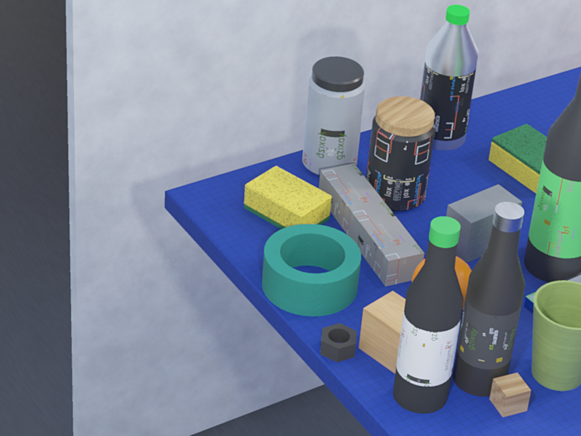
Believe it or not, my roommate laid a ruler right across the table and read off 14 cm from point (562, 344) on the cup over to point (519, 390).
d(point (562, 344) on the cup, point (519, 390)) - 14 cm
